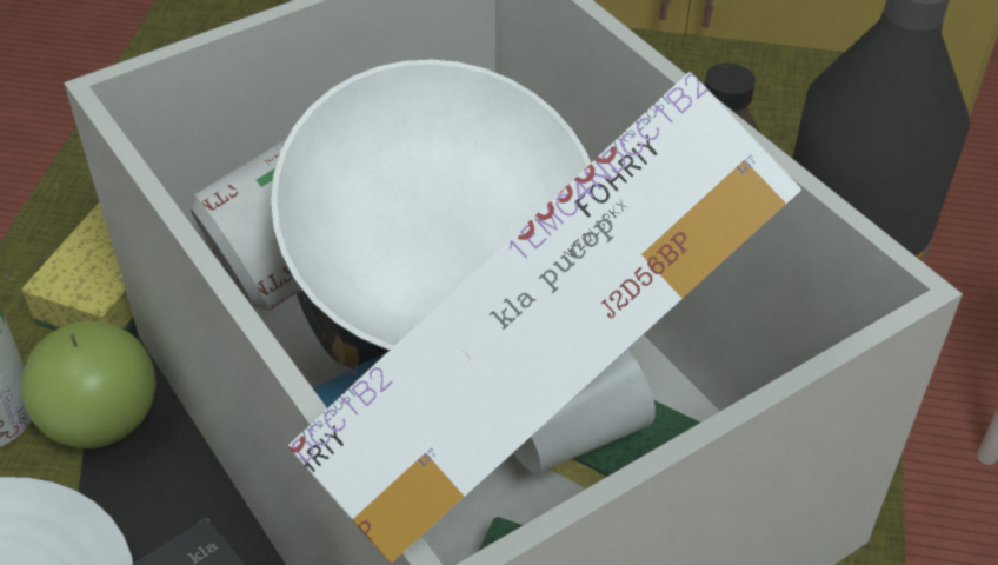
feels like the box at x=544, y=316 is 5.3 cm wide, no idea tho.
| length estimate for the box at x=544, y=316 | 20.6 cm |
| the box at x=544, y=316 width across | 5.9 cm |
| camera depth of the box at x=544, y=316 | 48.4 cm |
